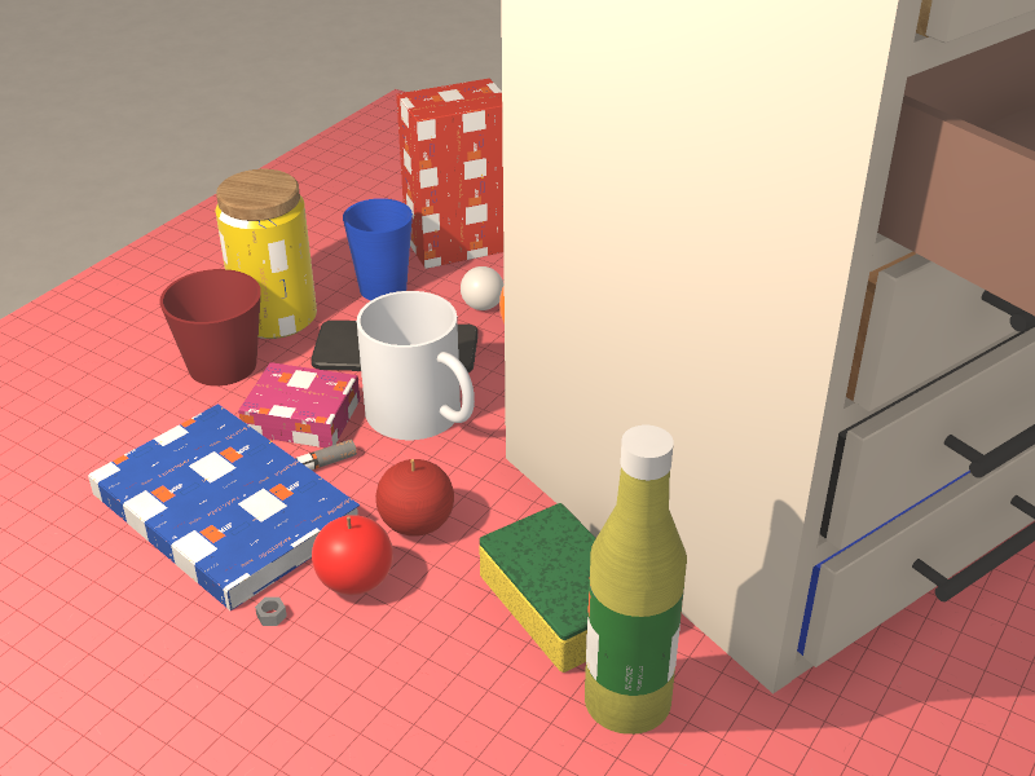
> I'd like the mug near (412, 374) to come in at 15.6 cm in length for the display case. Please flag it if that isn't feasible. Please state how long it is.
approx. 12.8 cm
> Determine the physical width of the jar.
approx. 7.7 cm
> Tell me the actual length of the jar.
approx. 15.9 cm
